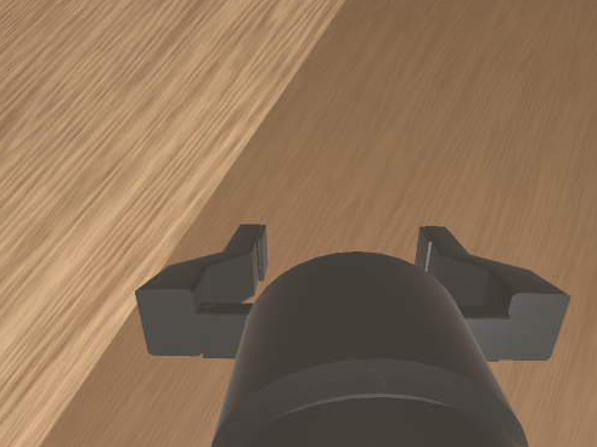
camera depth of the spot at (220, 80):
32.4 centimetres
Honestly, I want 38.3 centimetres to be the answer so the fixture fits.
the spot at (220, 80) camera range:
32.4 centimetres
